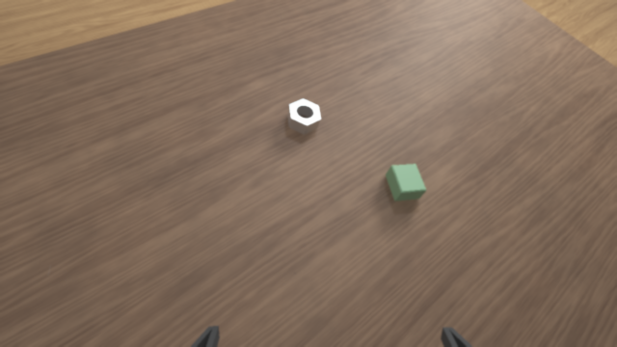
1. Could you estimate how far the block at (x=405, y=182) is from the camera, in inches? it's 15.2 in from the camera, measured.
15.2
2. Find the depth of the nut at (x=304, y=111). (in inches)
16.9
